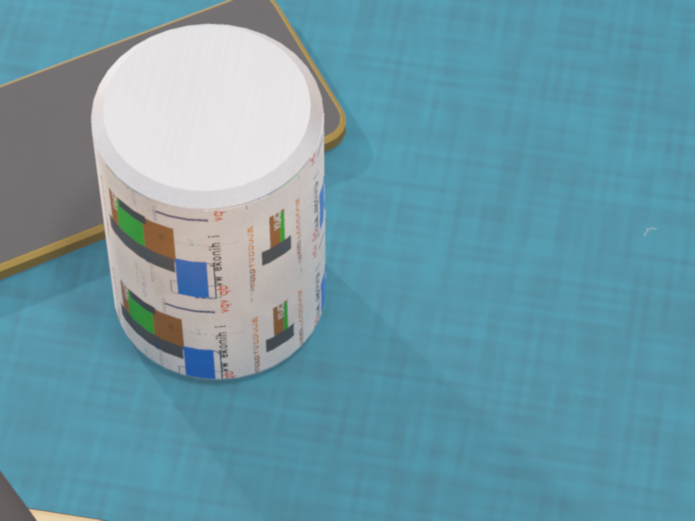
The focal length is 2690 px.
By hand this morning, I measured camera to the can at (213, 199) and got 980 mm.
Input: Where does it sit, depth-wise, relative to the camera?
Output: 980 mm
